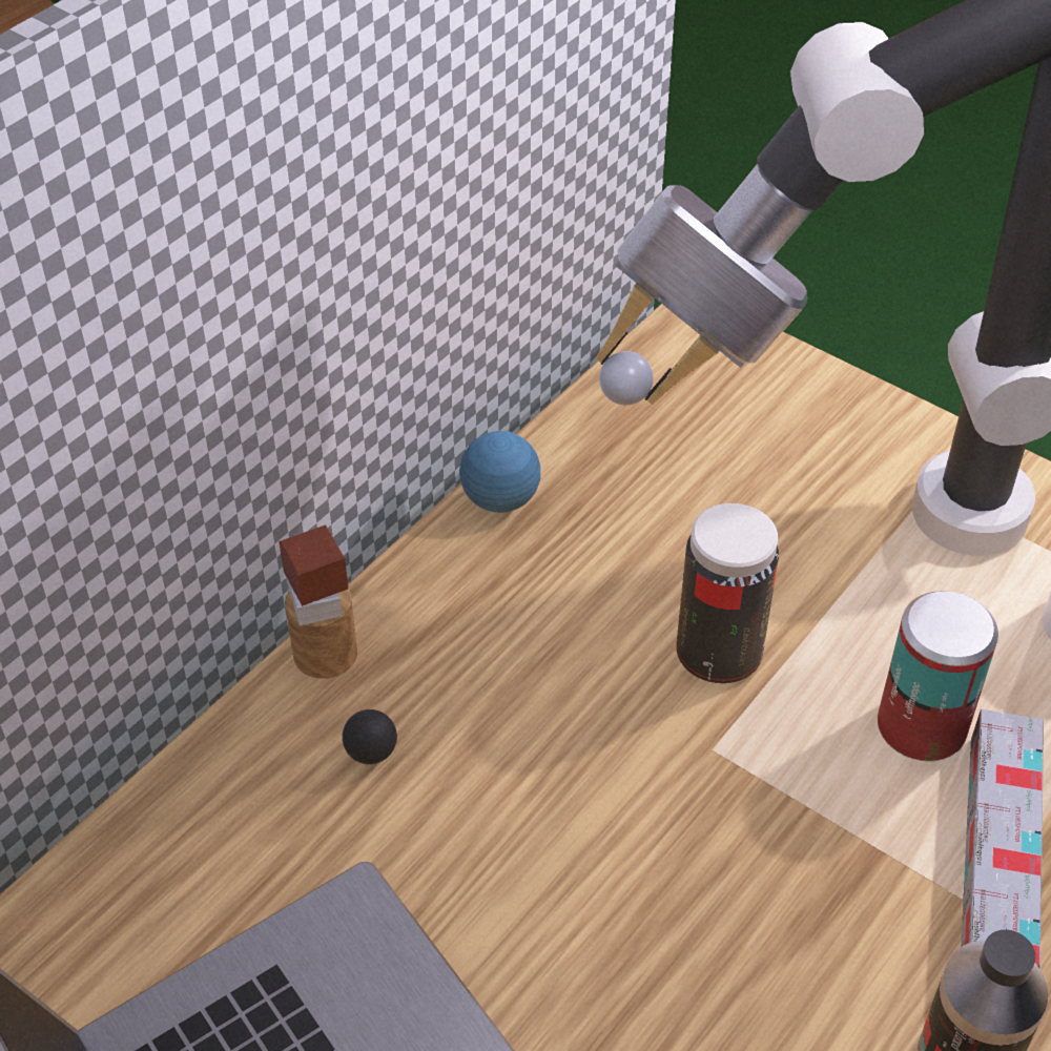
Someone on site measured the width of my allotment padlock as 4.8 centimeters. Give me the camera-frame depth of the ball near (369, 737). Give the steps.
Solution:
Actual span ≈ 3.8 cm
Opposite edges: (350, 755), (388, 718)
Span in pixels = √((388 − 350)² + (755 − 718)²) = 53 px
Focal length ≈ 1740 px
Distance = focal length × actual span ÷ span in pixels = 1740 × 3.8 ÷ 53 = 124.8 cm
